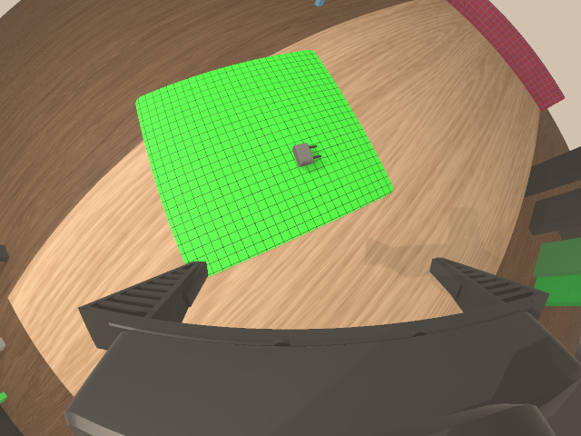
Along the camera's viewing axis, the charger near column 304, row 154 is 403 mm out.
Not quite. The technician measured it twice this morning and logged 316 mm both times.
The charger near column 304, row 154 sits 316 mm from the camera.
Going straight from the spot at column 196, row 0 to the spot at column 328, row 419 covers 1845 mm.
